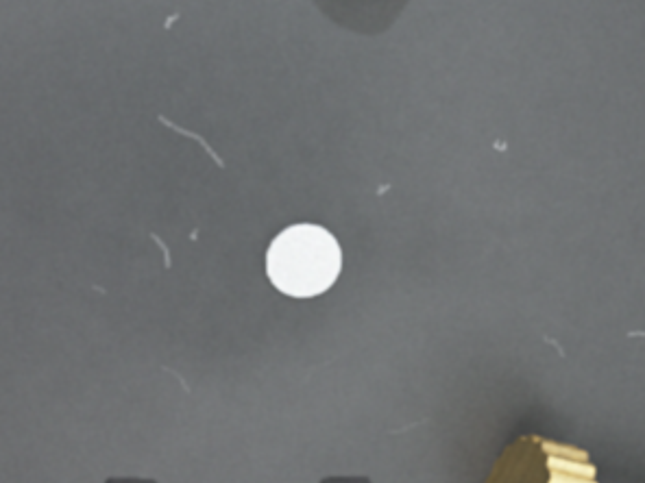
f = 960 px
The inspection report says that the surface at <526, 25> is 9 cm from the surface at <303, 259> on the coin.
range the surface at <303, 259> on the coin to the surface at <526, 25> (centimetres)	9
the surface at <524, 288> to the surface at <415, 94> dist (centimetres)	7
